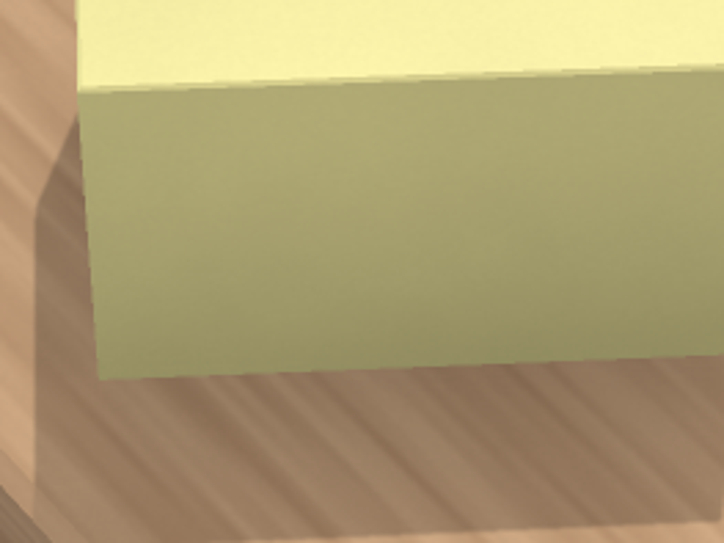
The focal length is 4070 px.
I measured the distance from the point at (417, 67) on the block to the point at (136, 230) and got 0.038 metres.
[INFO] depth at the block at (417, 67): 0.433 metres
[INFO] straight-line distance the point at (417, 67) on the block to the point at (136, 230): 0.038 metres
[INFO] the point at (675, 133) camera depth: 0.44 metres
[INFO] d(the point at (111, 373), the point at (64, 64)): 0.051 metres
